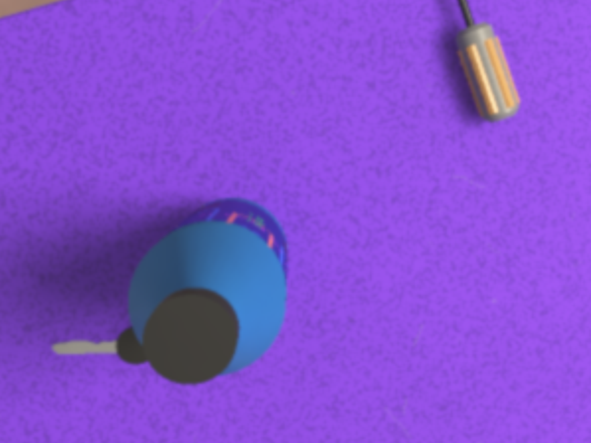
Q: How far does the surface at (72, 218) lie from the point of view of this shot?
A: around 46.3 cm
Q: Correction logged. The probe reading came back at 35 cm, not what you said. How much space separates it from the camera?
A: 35 cm
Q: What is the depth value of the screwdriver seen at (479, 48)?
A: around 32.6 cm
